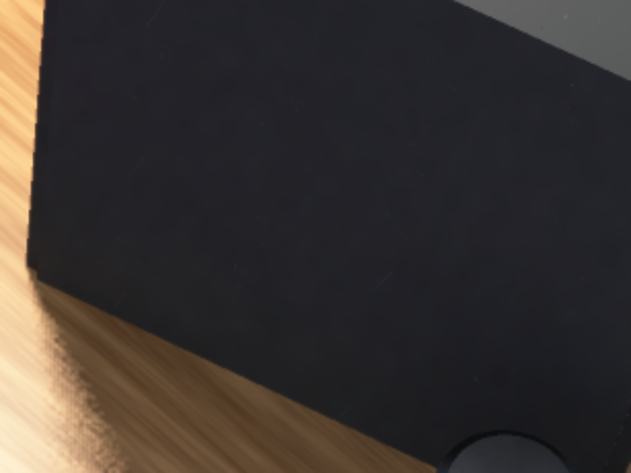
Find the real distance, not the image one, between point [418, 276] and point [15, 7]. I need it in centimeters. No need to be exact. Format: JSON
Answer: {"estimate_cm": 27}
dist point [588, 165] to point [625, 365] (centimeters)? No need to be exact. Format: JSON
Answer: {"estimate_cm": 11}
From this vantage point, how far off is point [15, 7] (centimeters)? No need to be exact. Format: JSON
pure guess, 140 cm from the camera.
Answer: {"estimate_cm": 134}
